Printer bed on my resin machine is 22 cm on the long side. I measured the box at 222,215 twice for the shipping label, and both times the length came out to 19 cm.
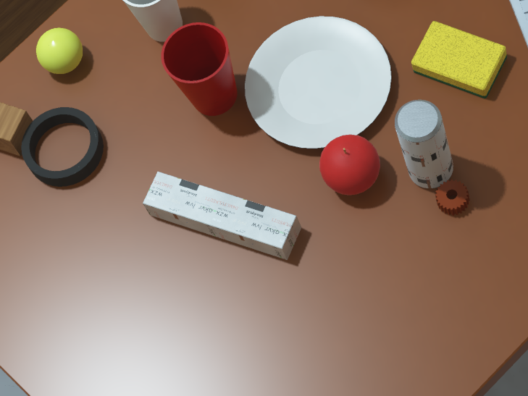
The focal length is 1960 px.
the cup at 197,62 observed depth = 242 cm
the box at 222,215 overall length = 19 cm
